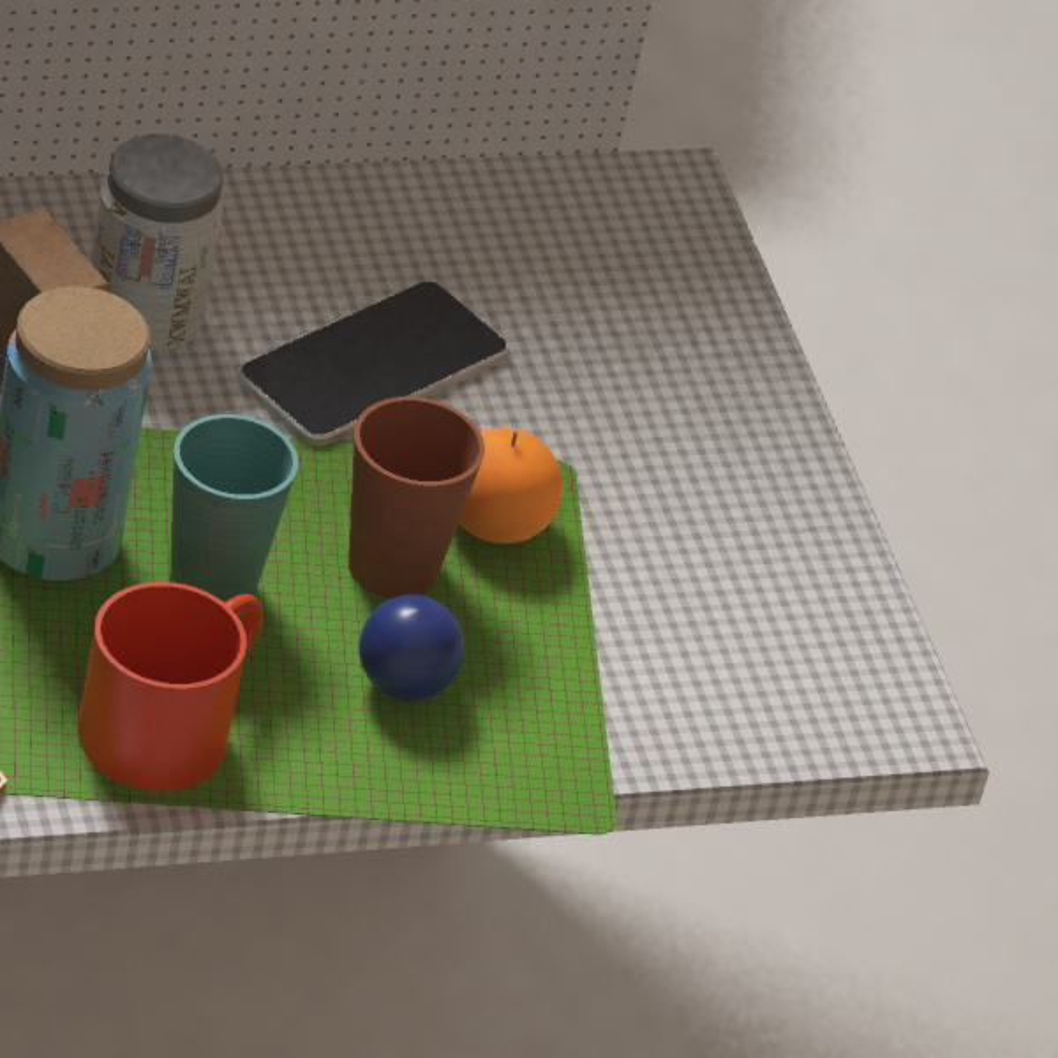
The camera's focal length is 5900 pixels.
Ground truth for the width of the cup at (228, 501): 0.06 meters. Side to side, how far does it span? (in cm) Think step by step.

Real size ≈ 6.0 cm, as given
There's nothing to calculate: the width is 6.0 cm.
